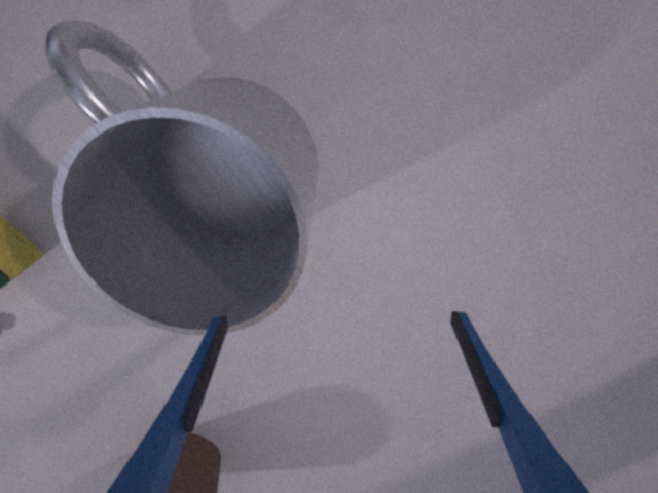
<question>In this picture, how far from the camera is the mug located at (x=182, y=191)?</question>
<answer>about 229mm</answer>
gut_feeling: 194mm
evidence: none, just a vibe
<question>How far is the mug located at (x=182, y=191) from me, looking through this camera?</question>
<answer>about 229mm</answer>
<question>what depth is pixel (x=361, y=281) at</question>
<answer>about 259mm</answer>
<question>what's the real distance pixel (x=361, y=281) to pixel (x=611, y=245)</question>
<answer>about 150mm</answer>
